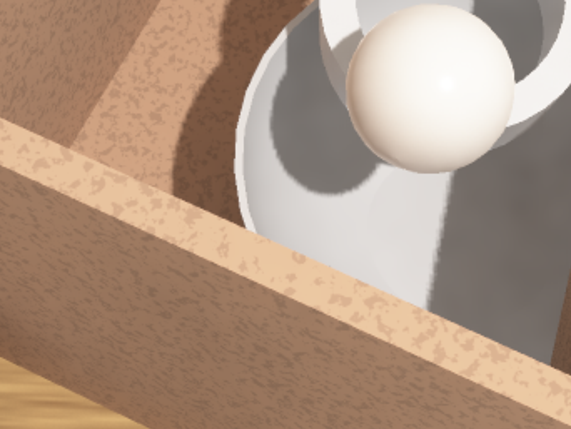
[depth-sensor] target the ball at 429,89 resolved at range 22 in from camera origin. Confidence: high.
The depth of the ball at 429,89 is 22 in.
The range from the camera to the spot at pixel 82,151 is 31.3 in.
